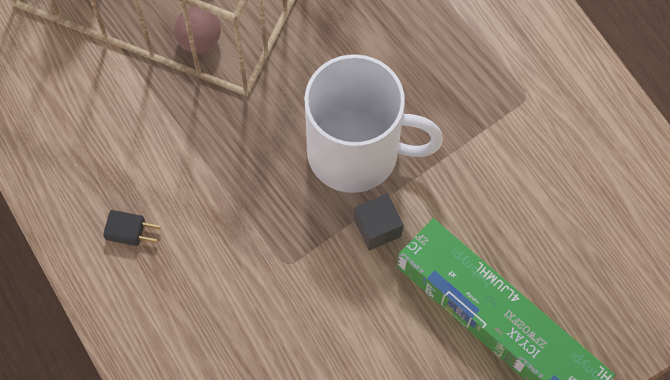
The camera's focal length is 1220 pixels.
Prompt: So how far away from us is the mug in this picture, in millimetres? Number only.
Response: 1116

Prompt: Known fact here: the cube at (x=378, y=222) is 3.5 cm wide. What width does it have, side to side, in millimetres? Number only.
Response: 35

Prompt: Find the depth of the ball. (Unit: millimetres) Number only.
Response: 1093

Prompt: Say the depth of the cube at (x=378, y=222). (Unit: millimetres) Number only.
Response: 1037

